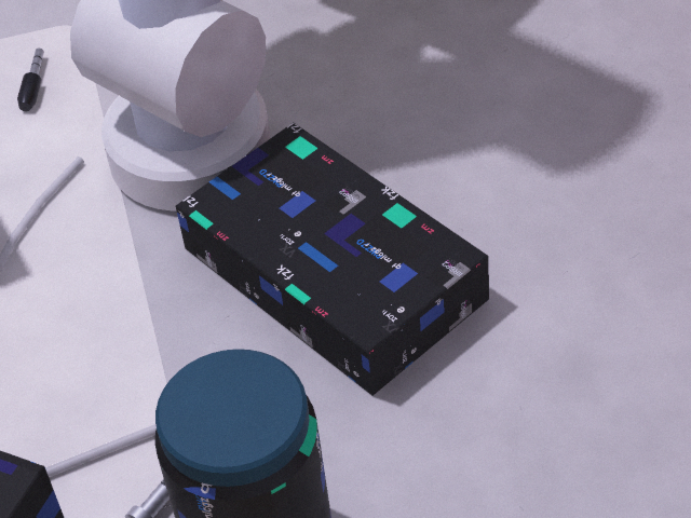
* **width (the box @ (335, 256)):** 0.105 m
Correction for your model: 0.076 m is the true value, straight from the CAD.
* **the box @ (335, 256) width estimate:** 0.076 m
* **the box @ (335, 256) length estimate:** 0.125 m
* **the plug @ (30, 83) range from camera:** 0.79 m
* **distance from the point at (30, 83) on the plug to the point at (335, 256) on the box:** 0.211 m
